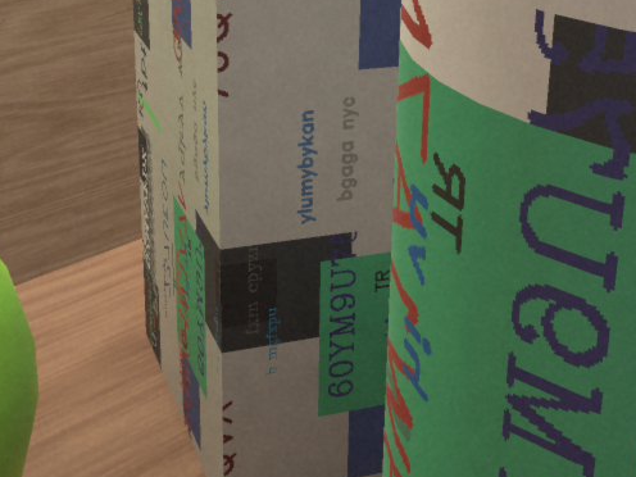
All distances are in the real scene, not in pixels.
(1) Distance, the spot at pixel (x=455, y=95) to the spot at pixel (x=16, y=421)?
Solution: About 104 mm
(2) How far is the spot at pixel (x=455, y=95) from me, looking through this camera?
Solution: About 106 mm
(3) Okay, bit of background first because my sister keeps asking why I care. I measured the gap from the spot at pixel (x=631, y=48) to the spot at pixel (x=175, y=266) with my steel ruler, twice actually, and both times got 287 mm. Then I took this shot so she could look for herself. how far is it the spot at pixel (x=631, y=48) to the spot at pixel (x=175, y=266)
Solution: 287 mm
